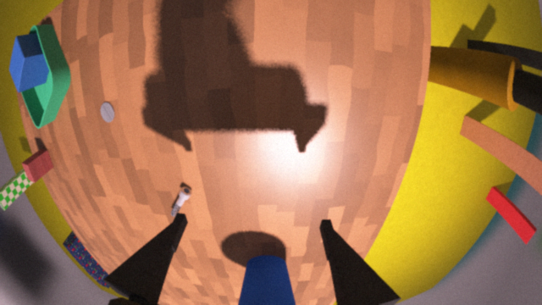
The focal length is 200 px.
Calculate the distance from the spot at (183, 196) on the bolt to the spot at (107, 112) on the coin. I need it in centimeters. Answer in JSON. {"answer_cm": 12.2}
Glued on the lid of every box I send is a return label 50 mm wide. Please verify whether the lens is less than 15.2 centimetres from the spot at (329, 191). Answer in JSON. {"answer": false}
